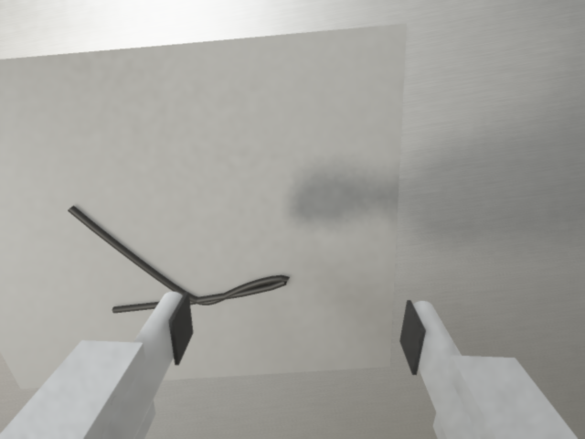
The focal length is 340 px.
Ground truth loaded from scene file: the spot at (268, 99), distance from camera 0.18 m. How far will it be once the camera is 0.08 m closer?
0.1 m
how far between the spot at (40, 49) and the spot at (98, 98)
0.034 m
